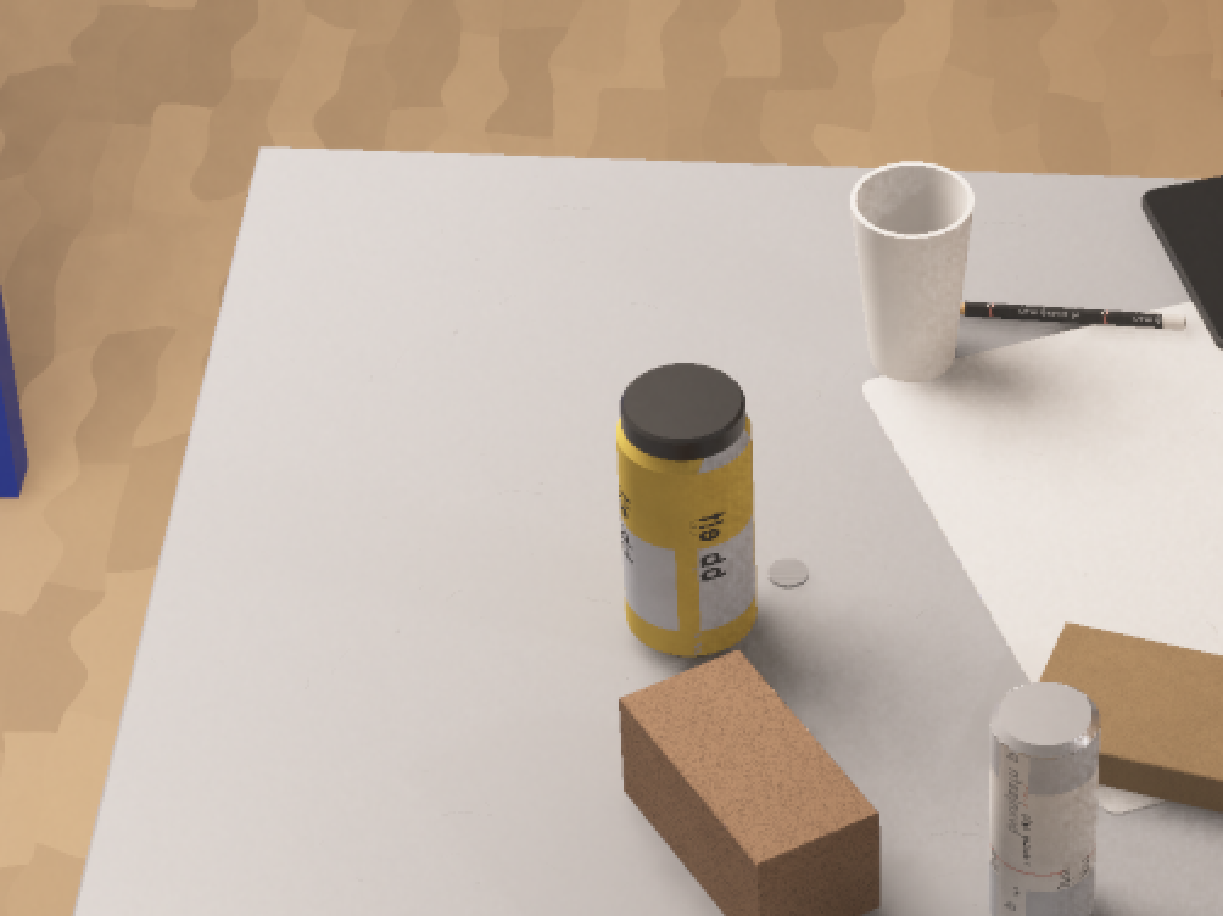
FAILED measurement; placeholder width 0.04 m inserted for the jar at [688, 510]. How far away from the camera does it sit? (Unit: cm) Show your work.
Real span ≈ 6.8 cm
Endpoints: (621, 512), (753, 508)
Apparent span = √((753 - 621)² + (512 - 508)²) = 132 px
Focal length ≈ 5210 px
Distance from the camera = focal length · real span / apparent span = 5210 · 6.8 / 132 = 268.4 cm
